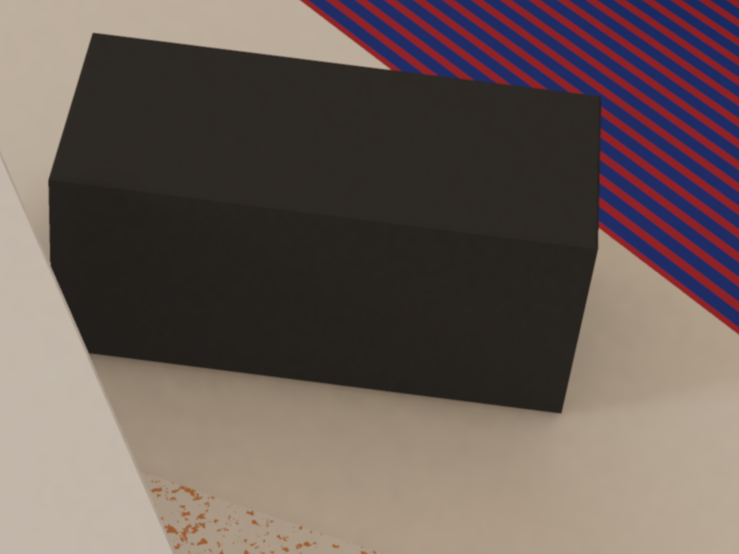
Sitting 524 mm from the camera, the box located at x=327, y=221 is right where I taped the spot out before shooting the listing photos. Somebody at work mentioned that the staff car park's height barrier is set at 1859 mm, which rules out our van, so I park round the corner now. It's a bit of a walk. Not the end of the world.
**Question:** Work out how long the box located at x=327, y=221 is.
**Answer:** It's 134 mm long.

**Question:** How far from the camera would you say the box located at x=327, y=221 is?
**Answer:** It's 524 mm away.

